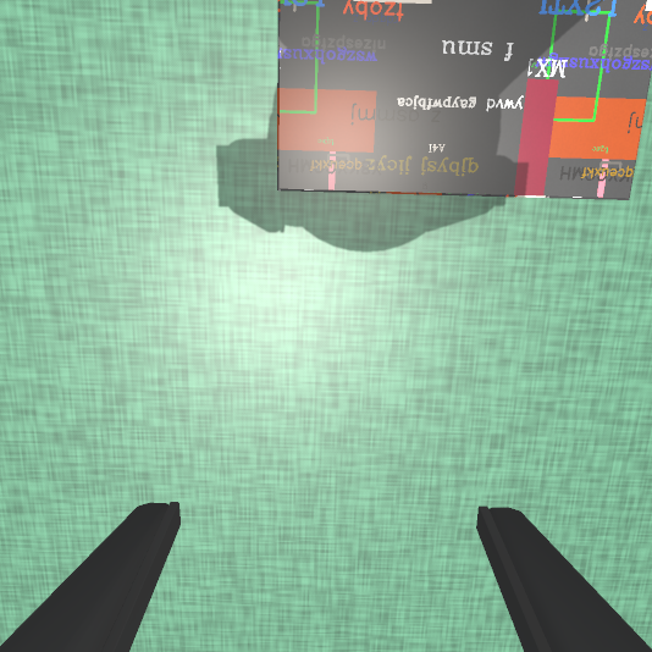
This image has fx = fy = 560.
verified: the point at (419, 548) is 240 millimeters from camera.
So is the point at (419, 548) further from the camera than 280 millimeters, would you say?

no

